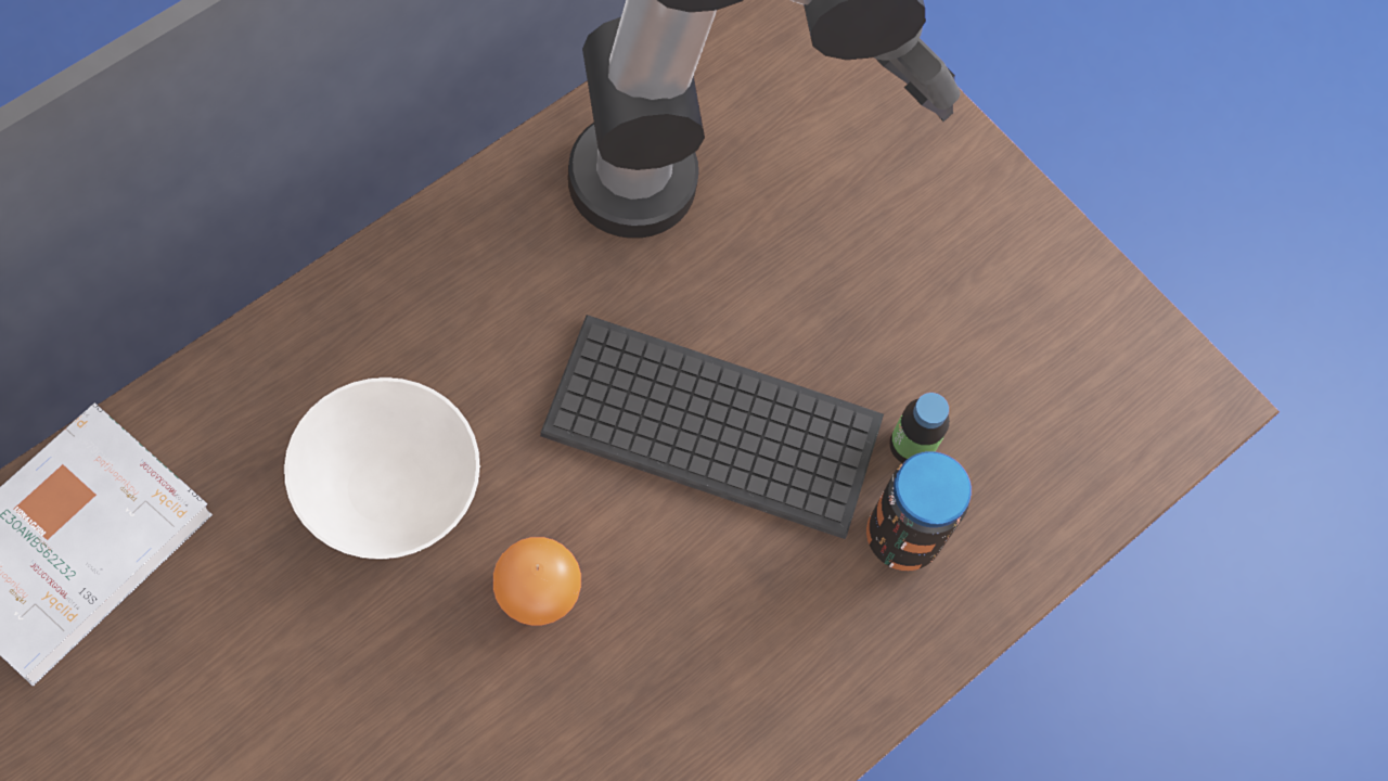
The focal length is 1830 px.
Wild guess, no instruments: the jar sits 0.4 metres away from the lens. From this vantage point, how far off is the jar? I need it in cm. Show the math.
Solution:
Physical span ≈ 7.0 cm
Edge pixels: (884, 491), (954, 531)
Span in the image = √((954 - 884)² + (531 - 491)²) = 81 px
Depth = focal length × physical span / span in the image = 1830 × 7.0 / 81 = 158.1 cm
